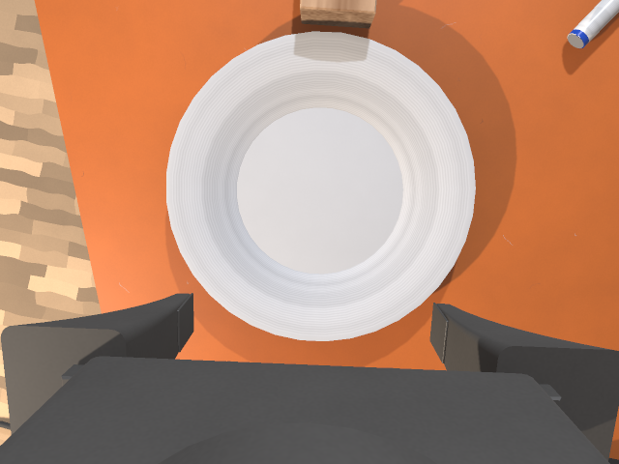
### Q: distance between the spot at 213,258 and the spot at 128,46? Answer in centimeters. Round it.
12

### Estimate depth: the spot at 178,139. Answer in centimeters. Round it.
24

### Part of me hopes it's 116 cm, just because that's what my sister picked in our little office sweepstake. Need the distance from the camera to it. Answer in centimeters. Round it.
24

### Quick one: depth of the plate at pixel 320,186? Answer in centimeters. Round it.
25

